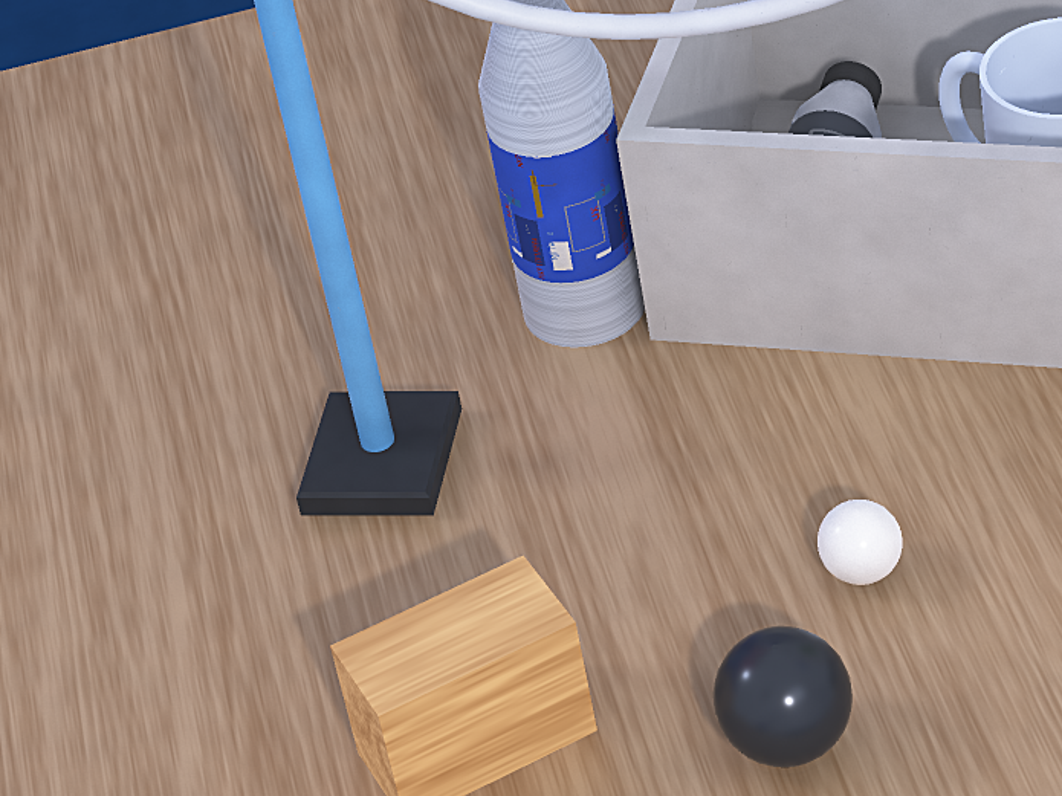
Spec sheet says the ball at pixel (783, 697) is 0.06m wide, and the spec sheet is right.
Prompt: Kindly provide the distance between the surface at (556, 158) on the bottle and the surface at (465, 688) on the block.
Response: Approx. 0.31m

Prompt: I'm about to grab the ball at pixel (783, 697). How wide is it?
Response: 0.06m

